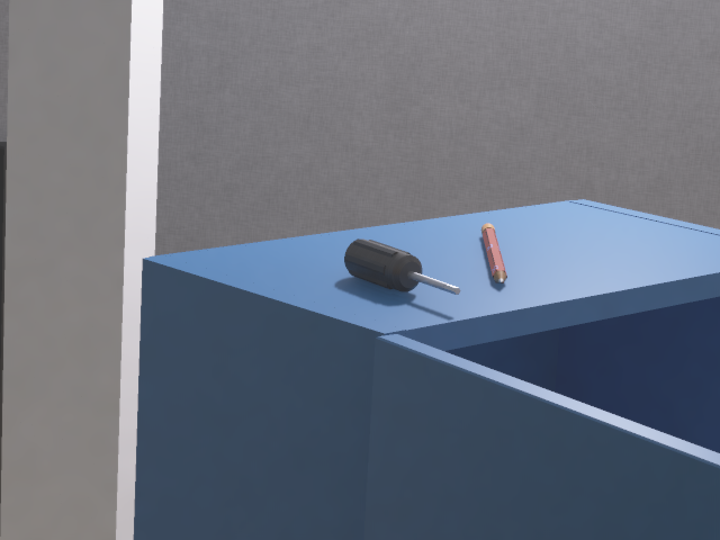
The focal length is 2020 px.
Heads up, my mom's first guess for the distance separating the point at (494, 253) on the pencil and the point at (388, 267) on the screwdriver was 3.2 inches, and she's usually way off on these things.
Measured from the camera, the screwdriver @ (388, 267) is 43.6 inches away.
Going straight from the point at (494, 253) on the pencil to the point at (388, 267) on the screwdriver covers 4.2 inches.
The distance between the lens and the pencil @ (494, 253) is 46.9 inches.
